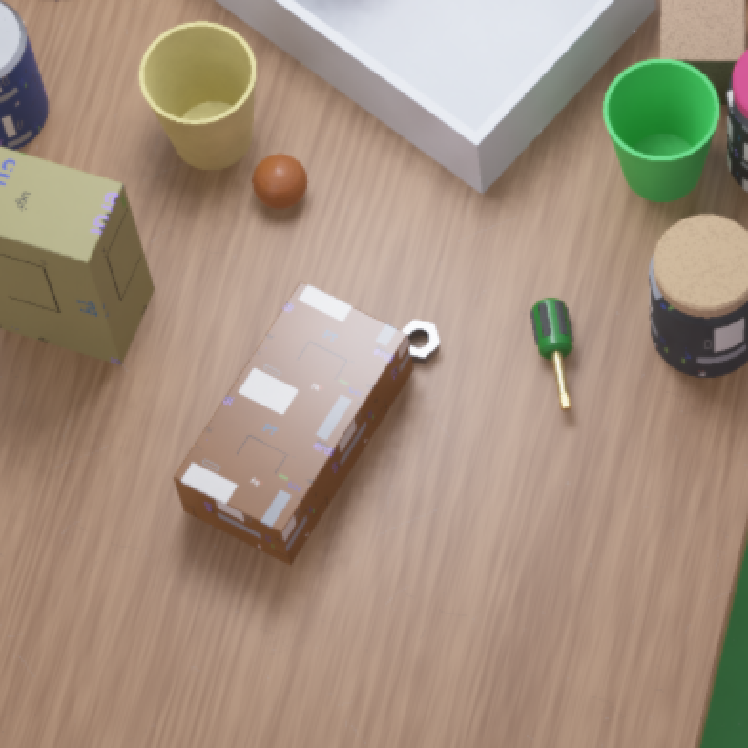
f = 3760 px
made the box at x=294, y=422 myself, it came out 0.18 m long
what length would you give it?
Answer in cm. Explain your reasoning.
True size: about 18.0 cm, as given
No estimate is needed, so the answer is 18.0 cm.
